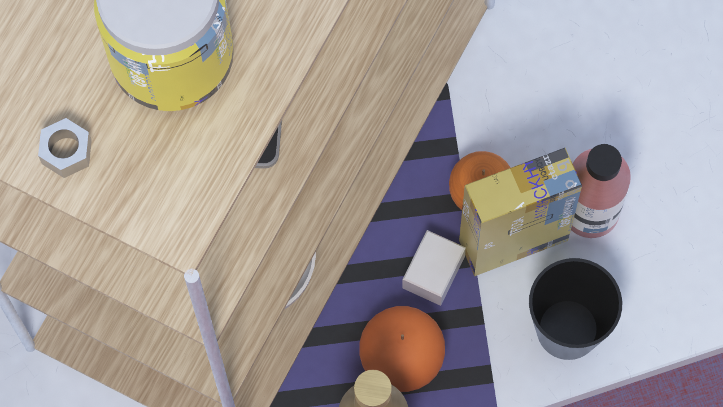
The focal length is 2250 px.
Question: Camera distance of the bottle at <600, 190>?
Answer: 1.99 meters

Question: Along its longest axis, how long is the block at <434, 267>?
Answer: 0.06 meters

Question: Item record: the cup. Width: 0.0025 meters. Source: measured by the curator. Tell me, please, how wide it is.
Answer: I think there's been a mix-up: it looks like 0.09 meters, not 0.0025 meters.

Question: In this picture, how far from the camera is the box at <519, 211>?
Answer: 1.94 meters

